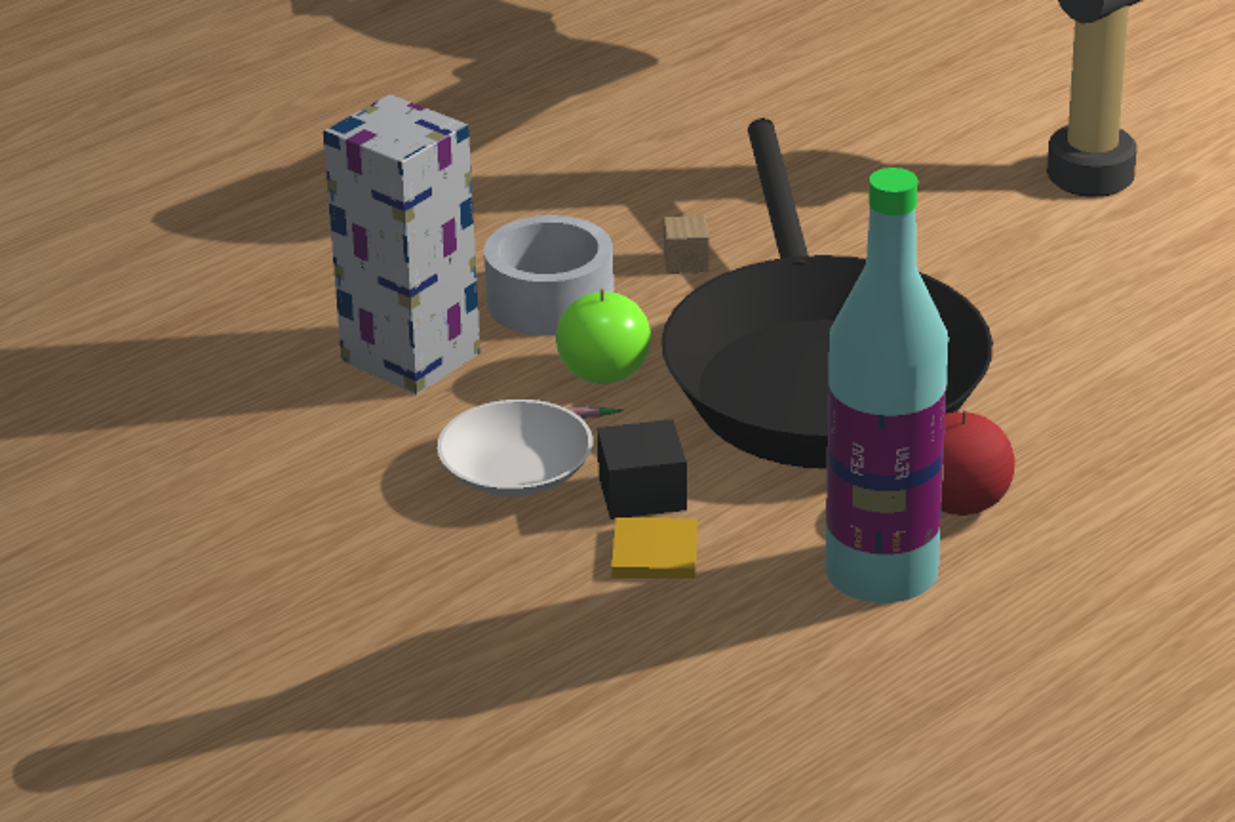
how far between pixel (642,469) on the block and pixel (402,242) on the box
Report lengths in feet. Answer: Roughly 0.8 feet.
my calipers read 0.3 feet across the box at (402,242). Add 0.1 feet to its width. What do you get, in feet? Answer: 0.4 feet.
